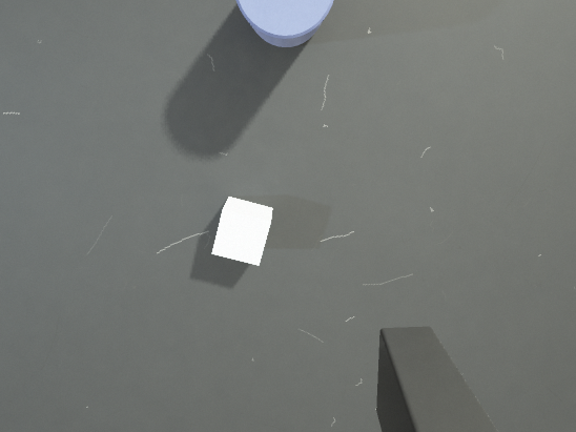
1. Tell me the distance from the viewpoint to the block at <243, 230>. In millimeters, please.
242
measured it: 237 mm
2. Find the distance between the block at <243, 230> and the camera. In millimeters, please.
237
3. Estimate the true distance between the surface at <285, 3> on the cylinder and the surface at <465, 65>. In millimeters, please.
112
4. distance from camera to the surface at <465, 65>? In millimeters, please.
238
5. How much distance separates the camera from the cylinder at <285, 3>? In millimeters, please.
173
